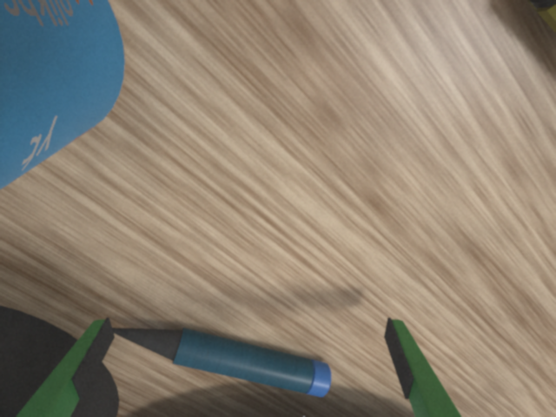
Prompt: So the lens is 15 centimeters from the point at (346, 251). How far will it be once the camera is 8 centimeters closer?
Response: 7 centimeters

